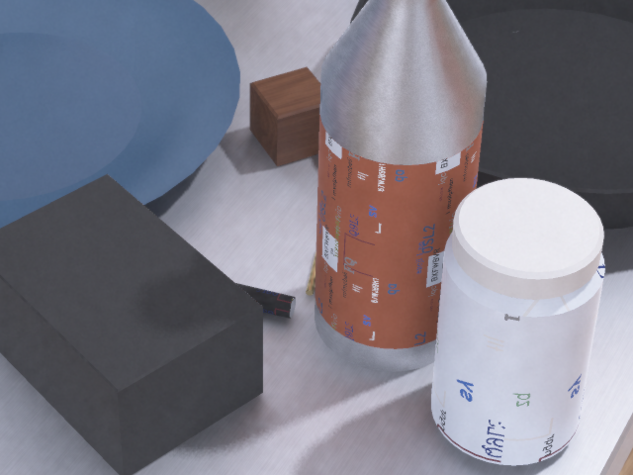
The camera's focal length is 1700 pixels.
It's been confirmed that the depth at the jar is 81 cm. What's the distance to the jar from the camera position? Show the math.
Distance from the camera = 81.0 cm (given)
So the depth is 81.0 cm.
